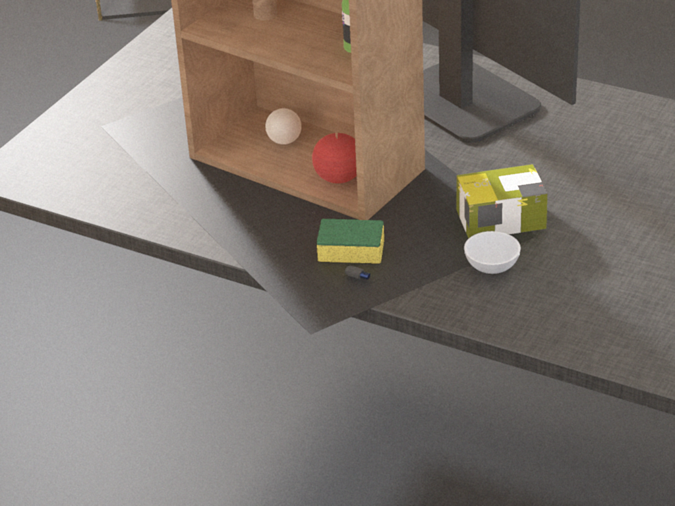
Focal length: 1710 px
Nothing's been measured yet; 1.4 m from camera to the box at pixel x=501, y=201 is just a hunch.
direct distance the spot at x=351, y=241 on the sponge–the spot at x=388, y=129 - 0.19 m.
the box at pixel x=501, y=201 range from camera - 2.49 m.
